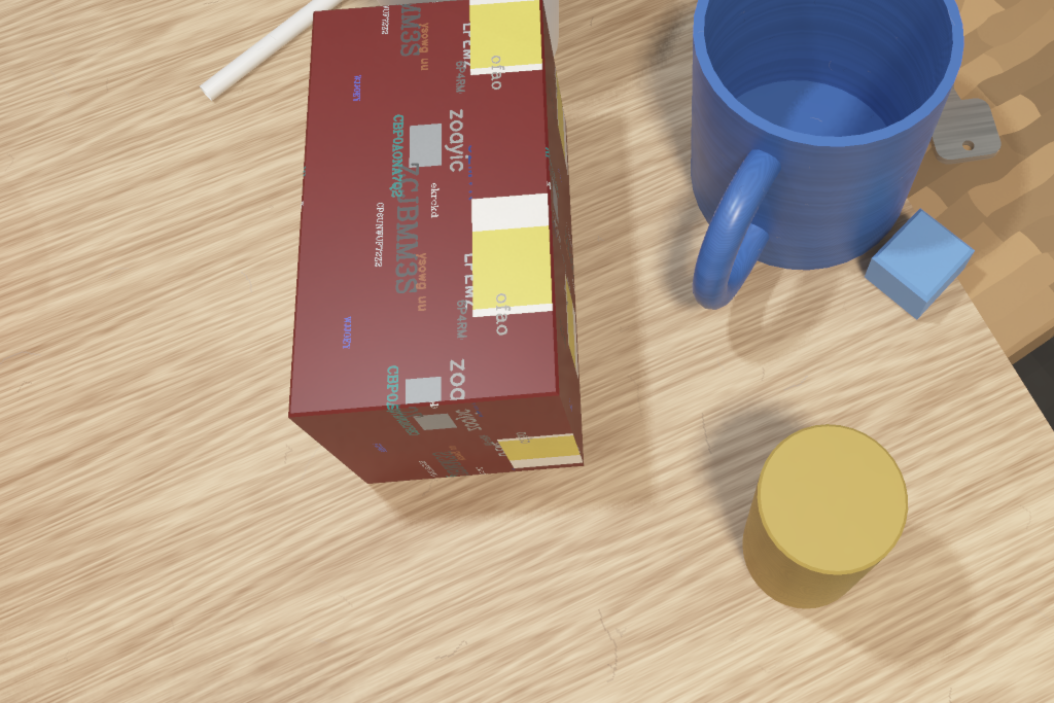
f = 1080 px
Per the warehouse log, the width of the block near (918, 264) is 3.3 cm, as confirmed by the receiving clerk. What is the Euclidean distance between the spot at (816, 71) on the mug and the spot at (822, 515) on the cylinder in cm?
20.6 cm
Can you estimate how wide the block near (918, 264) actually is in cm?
3.3 cm
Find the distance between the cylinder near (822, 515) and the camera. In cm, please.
30.1 cm
